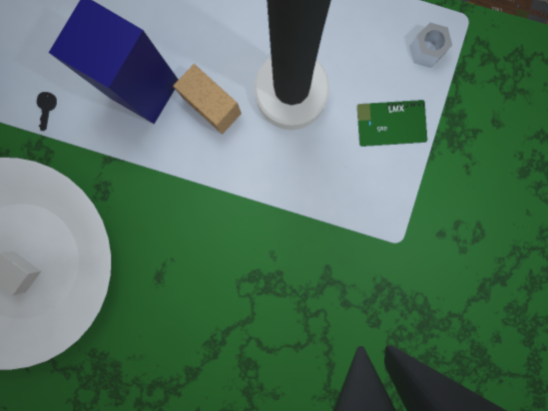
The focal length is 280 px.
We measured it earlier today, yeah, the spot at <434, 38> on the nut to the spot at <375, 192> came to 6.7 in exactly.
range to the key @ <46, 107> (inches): 12.3
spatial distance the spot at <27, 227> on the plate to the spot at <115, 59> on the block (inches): 8
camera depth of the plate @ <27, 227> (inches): 11.9
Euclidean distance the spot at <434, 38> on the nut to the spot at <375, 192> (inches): 6.7
